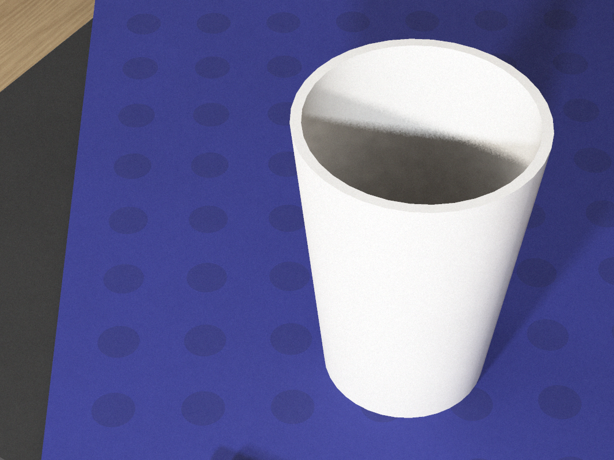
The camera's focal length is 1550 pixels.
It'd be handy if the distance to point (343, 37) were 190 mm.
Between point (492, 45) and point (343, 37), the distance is 57 mm.
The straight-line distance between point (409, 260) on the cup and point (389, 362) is 49 mm.
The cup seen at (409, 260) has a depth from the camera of 400 mm.
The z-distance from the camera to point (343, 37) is 589 mm.
